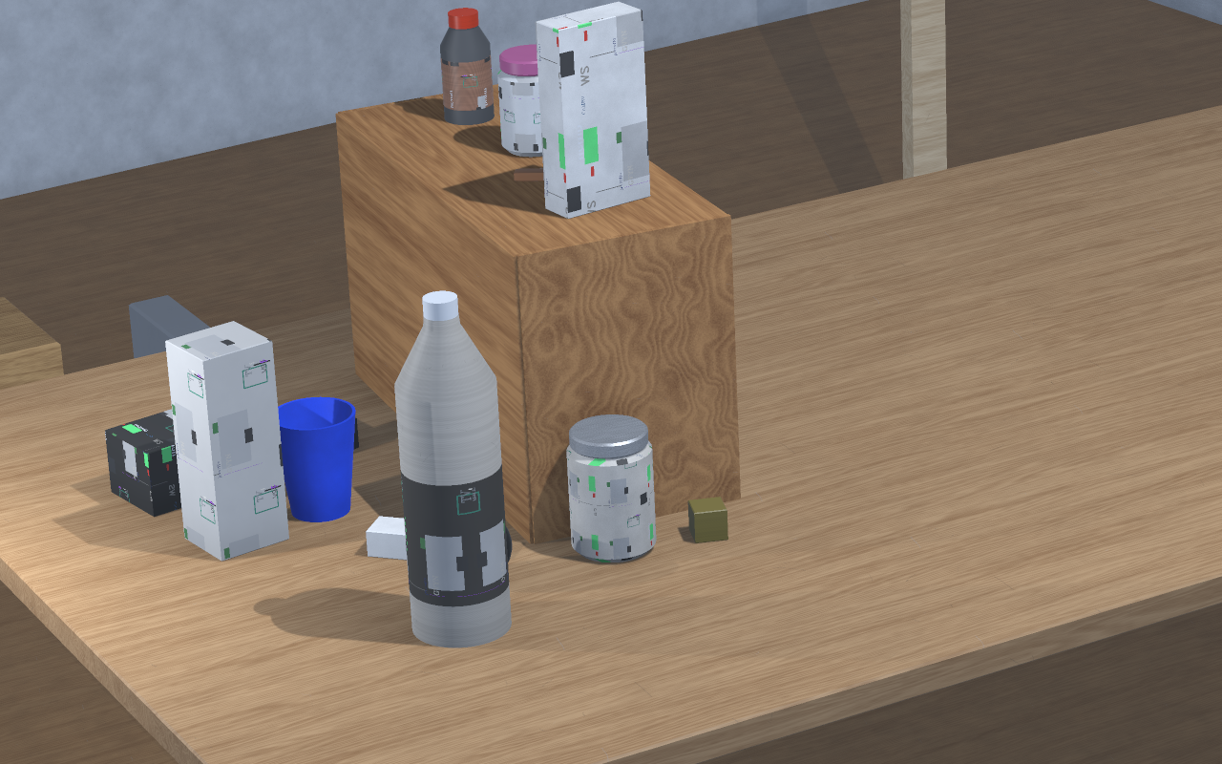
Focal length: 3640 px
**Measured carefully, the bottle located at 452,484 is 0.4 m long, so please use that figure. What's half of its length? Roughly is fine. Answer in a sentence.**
It works out to 0.2 m.

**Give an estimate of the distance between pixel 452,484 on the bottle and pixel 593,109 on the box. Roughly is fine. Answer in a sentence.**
It comes to 0.5 m.

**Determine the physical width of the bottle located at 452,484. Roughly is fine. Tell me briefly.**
0.1 m wide.

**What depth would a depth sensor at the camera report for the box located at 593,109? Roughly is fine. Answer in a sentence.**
That's 4.2 m.

